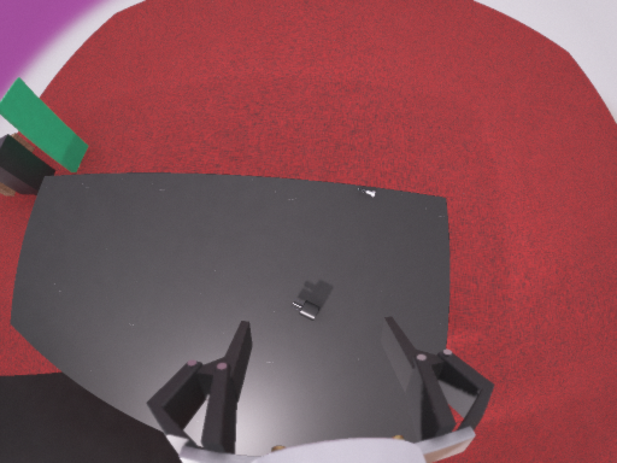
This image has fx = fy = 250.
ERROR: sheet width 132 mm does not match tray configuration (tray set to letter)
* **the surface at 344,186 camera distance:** 468 mm
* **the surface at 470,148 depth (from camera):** 1210 mm
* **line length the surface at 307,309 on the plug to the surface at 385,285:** 139 mm
